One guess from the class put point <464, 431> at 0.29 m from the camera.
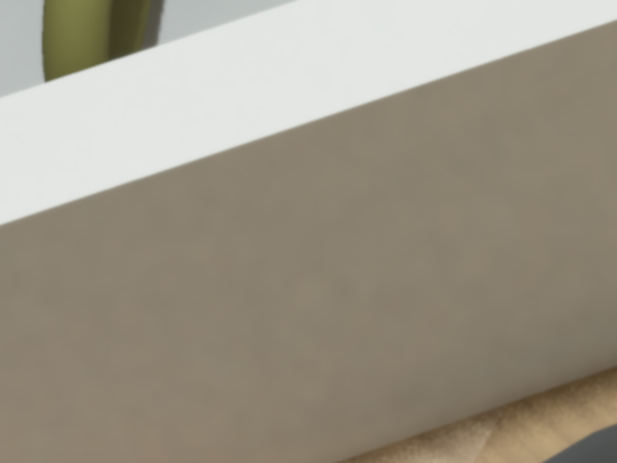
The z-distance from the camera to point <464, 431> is 0.428 m.
